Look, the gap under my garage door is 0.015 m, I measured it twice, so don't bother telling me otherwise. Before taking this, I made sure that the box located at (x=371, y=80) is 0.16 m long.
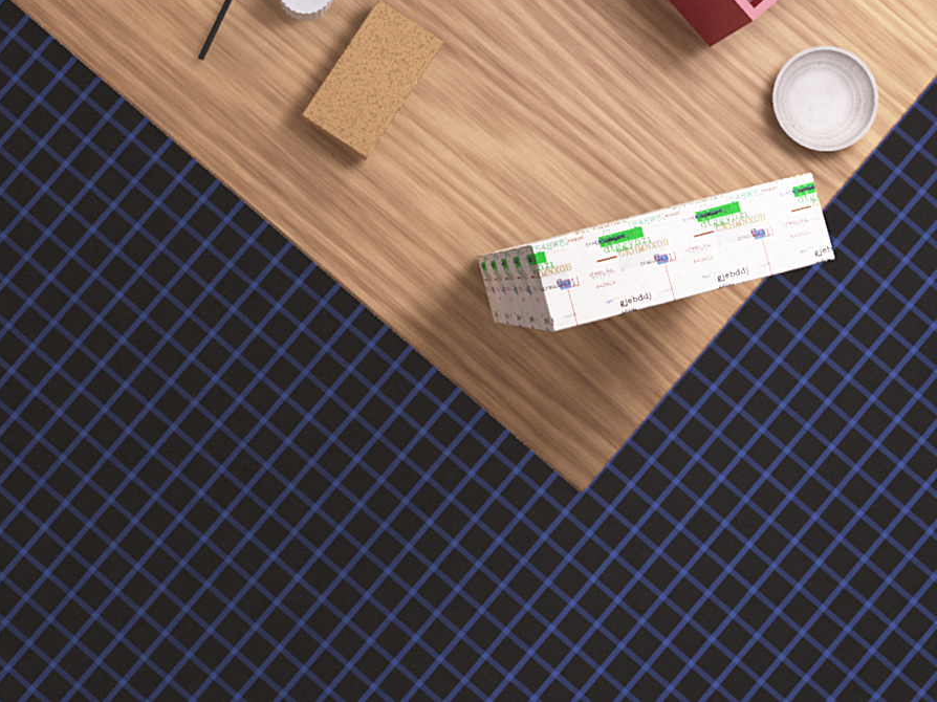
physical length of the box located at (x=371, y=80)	0.16 m
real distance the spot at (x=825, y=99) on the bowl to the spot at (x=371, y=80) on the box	0.52 m
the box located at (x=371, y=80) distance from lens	1.66 m
